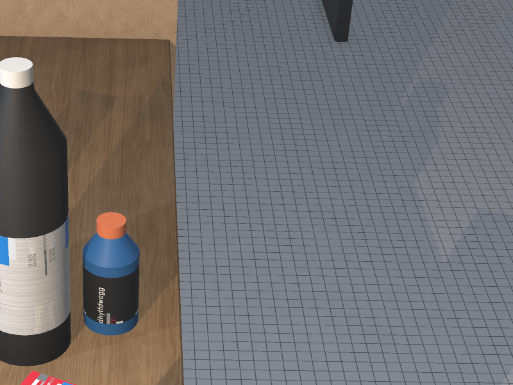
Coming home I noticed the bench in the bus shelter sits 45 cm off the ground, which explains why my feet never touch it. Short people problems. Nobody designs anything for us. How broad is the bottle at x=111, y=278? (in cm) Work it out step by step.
Distance: about 118.8 cm
Edges: (83, 273), (138, 273)
Size in the image = 138 - 83 = 55 px
Focal length: about 1170 px
True size = distance * size in the image / focal length = 118.8 * 55 / 1170 = 5.6 cm
